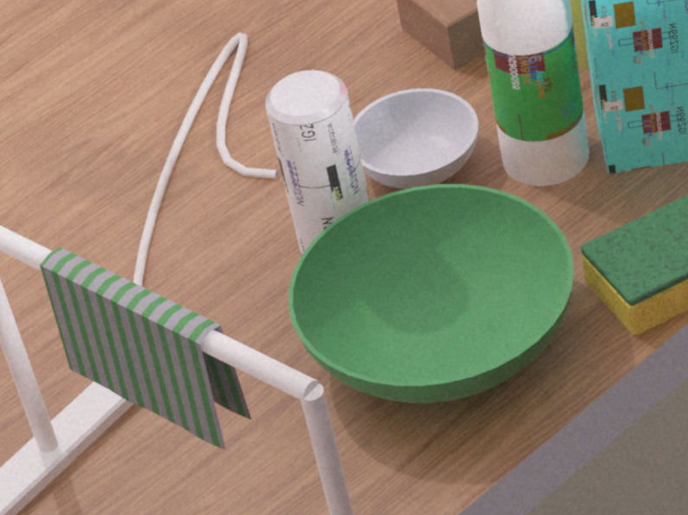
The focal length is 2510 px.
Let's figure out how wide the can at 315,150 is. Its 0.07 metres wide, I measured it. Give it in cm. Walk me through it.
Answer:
Actual span ≈ 7.0 cm (given)
So the width is 7.0 cm.
